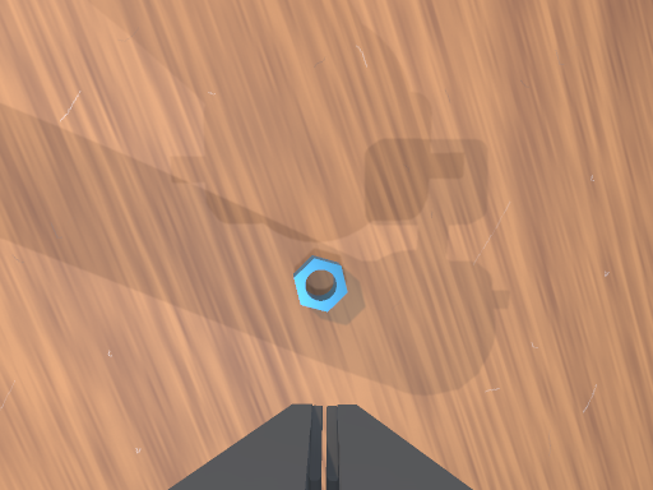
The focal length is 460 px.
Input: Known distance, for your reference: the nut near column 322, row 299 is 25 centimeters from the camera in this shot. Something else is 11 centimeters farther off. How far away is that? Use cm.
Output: 36
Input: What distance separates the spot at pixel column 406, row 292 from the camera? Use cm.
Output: 26.5
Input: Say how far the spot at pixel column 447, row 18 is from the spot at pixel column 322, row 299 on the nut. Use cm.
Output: 16.8
